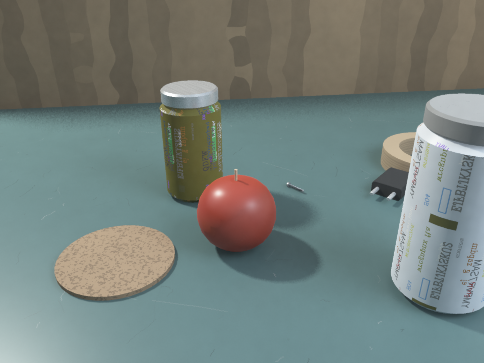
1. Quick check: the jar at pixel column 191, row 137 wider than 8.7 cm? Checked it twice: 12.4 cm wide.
yes
